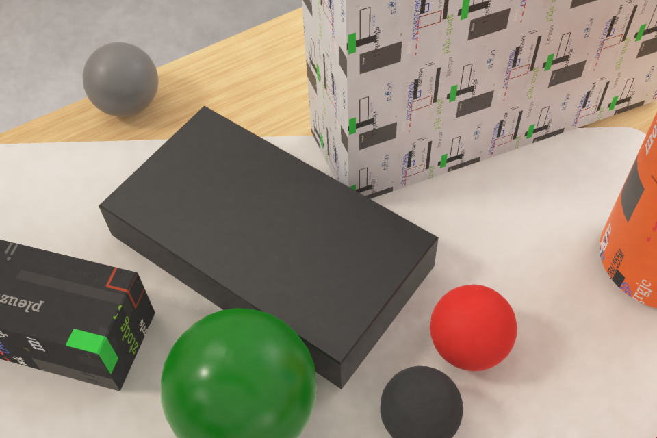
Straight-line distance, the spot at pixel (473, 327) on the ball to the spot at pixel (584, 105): 164 mm.
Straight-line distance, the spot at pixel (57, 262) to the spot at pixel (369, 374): 156 mm.
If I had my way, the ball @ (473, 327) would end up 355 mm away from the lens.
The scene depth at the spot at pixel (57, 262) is 380 mm.
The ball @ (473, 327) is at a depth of 359 mm.
